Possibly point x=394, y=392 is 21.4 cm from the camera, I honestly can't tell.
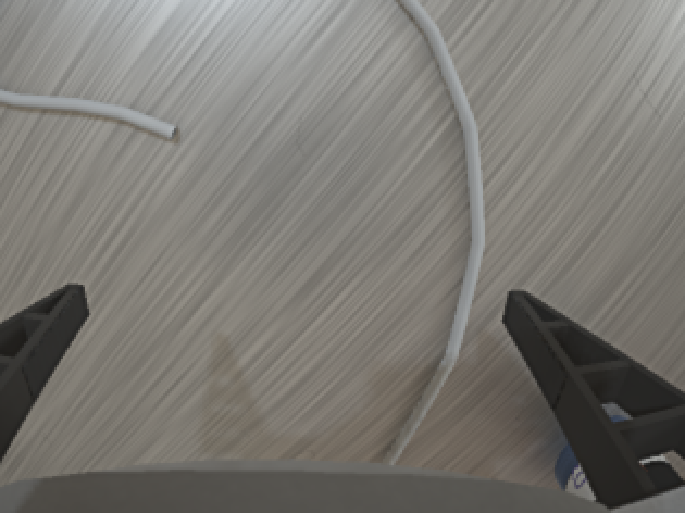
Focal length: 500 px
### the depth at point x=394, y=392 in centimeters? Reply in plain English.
Point x=394, y=392 is at a depth of 20.5 cm.

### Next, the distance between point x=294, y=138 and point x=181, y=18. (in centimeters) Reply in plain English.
The Euclidean distance from point x=294, y=138 to point x=181, y=18 measures 5.9 cm.

